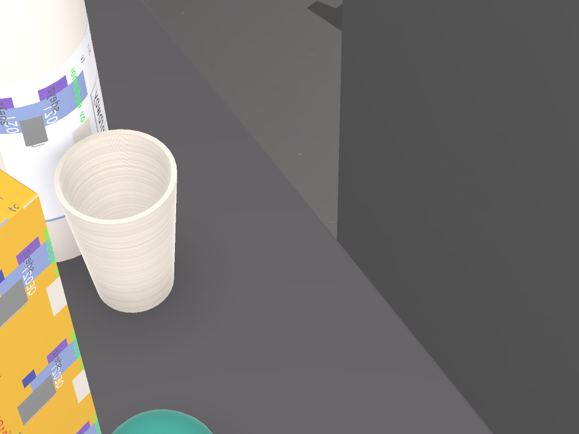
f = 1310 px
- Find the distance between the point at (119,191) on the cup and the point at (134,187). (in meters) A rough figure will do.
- 0.01 metres
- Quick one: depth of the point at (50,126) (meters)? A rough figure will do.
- 0.7 metres
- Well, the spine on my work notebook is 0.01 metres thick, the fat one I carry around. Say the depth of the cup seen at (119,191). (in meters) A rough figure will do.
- 0.75 metres
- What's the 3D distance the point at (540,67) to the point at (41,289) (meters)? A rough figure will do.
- 0.76 metres
